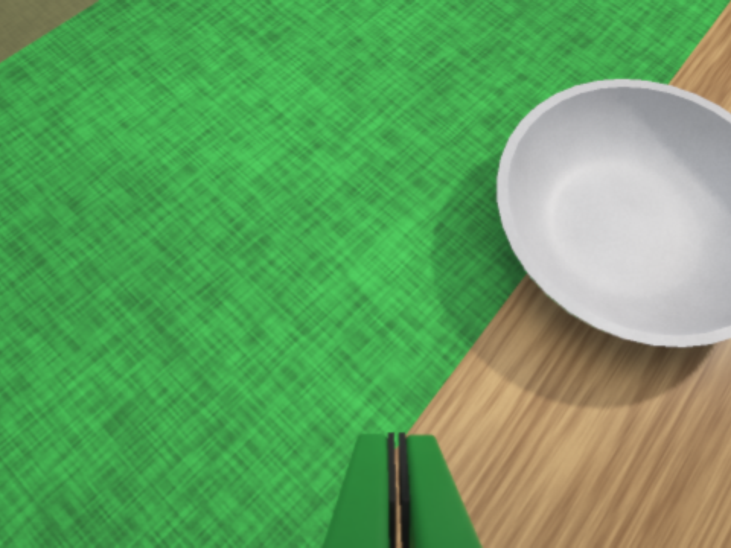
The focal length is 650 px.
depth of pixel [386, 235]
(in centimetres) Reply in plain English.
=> The camera depth at pixel [386, 235] is 20.1 cm.
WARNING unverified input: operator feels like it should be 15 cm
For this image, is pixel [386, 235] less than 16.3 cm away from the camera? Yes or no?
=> No.
